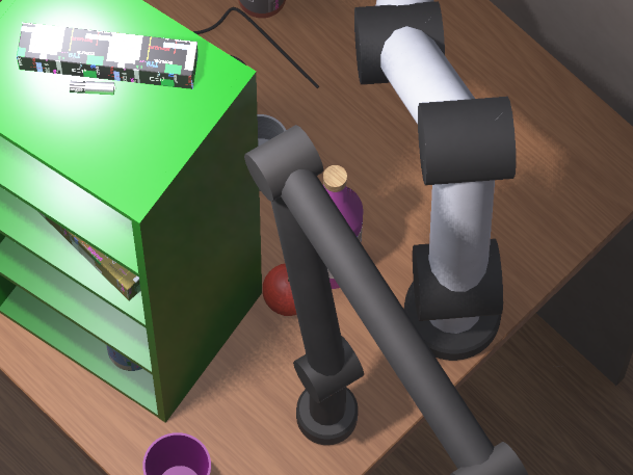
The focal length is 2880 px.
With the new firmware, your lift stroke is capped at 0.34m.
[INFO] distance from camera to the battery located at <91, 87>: 3.22m
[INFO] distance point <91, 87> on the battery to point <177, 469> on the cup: 0.75m
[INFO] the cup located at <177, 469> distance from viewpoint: 3.8m
